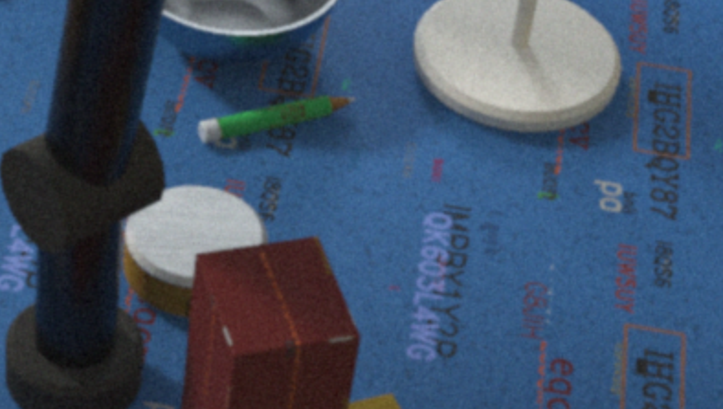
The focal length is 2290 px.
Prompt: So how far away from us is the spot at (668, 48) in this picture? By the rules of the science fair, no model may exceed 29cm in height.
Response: about 158.7cm

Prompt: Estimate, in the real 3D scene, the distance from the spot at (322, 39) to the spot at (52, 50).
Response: about 18.2cm

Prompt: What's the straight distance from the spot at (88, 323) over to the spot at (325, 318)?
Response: about 20.1cm

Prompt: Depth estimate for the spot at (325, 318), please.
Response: about 109.3cm

